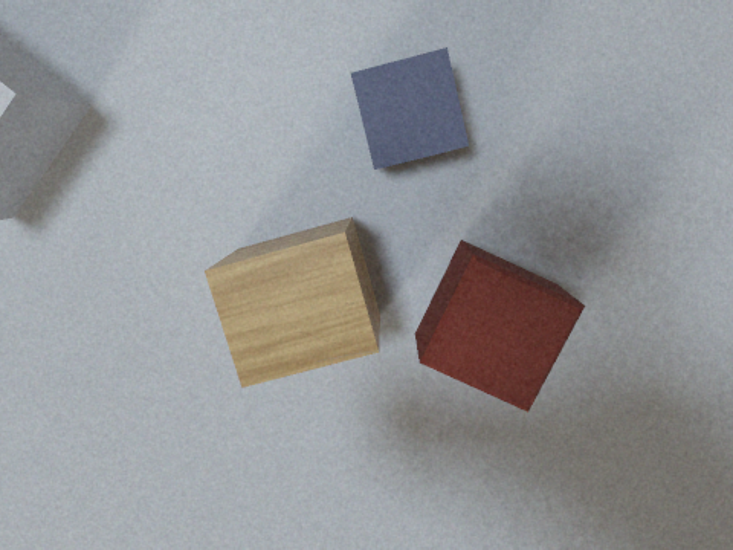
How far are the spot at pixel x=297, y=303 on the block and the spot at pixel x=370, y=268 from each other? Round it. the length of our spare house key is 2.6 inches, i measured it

2 inches

